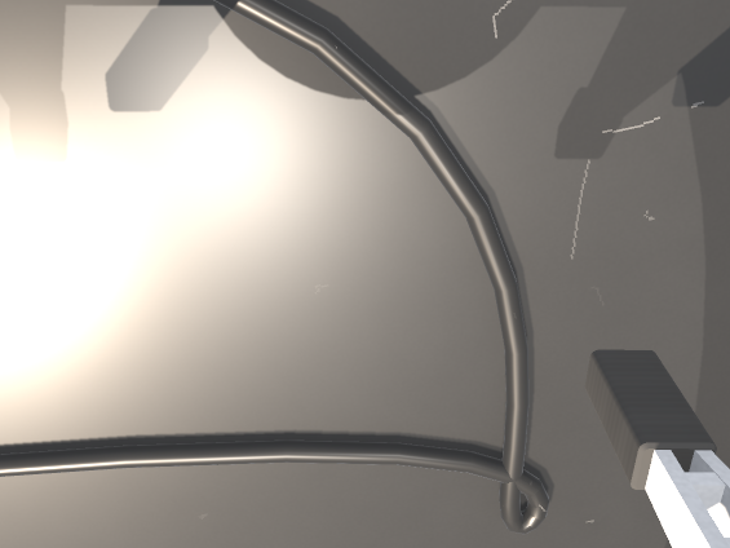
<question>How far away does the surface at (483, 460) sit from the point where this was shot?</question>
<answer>186 millimetres</answer>
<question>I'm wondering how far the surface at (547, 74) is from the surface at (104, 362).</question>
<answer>113 millimetres</answer>
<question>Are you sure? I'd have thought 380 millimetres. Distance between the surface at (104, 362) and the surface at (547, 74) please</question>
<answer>113 millimetres</answer>
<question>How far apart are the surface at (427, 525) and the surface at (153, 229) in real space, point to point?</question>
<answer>104 millimetres</answer>
